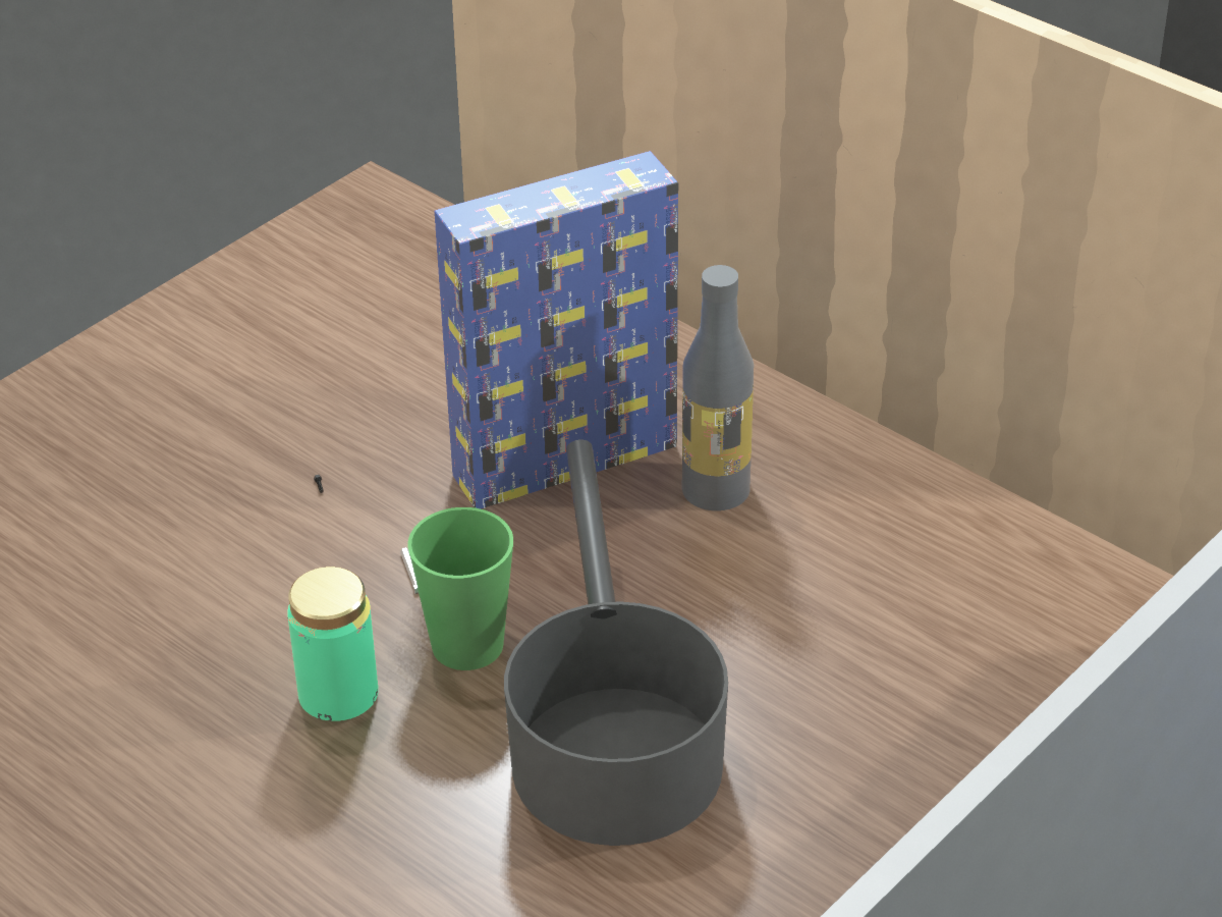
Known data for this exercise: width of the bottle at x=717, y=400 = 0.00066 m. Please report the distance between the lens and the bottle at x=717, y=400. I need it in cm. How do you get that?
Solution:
0.00066 m can't be right, so I'll go by the picture.
True size ≈ 5.9 cm
Endpoints: (682, 388), (753, 388)
Size in pixels = 753 - 682 = 71 px
Focal length ≈ 2530 px
Depth = focal length × true size / size in pixels = 2530 × 5.9 / 71 = 210.2 cm
